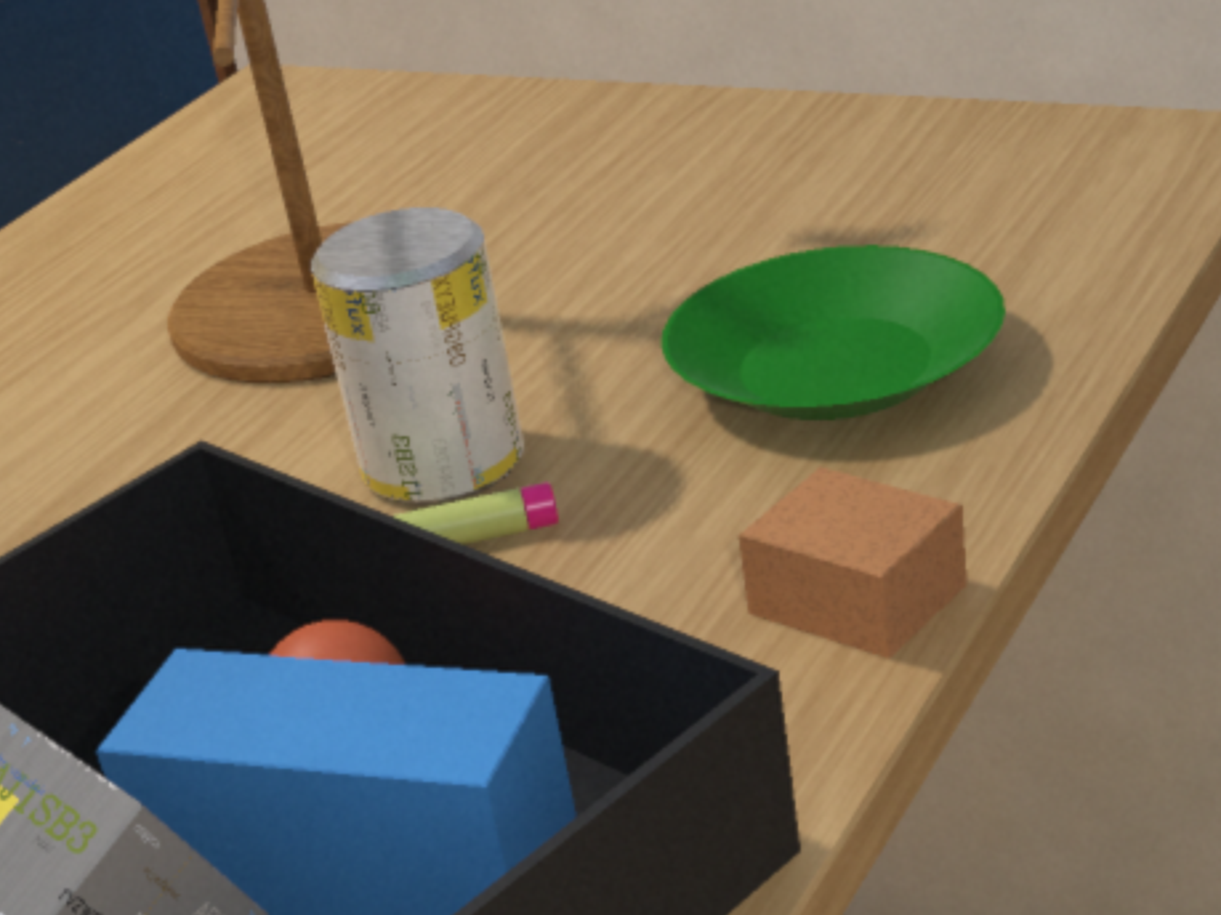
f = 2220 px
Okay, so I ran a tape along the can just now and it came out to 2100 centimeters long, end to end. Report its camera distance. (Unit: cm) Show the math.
2100 centimeters can't be right, so I'll go by the picture.
Real span ≈ 12.4 cm
Edges: (388, 214), (454, 499)
Span in the image = sqrt((454 - 388)^2 + (499 - 214)^2) = 293 px
Distance from the camera = focal length * real span / span in the image = 2220 * 12.4 / 293 = 94.0 cm
